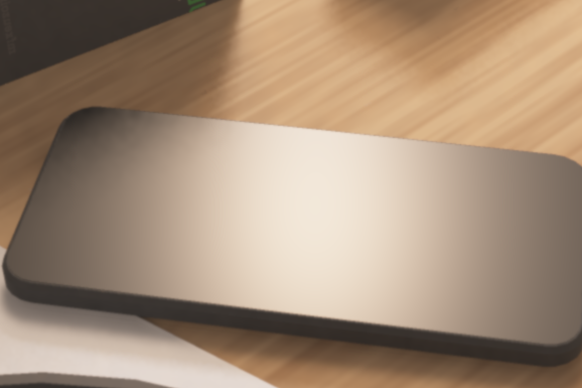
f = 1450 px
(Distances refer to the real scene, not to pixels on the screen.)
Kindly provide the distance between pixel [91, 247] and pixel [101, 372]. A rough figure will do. 4 cm
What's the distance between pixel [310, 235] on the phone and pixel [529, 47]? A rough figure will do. 12 cm
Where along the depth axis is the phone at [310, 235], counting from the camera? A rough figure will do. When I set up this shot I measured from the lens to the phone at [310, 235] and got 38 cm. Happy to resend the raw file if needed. 38 cm
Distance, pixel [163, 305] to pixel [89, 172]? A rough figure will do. 5 cm
